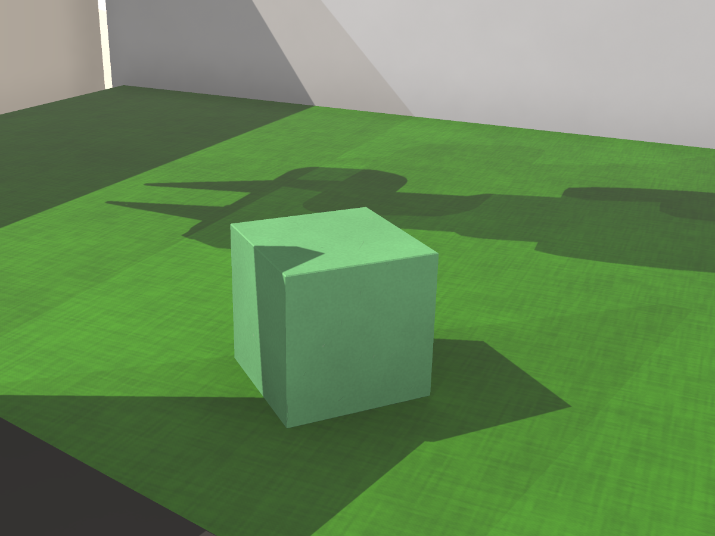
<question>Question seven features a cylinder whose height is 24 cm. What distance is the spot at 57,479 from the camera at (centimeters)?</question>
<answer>About 20.3 centimeters.</answer>
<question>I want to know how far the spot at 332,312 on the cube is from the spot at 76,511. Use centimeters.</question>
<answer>About 8.4 centimeters.</answer>
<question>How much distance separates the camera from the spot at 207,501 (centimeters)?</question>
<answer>About 21.6 centimeters.</answer>
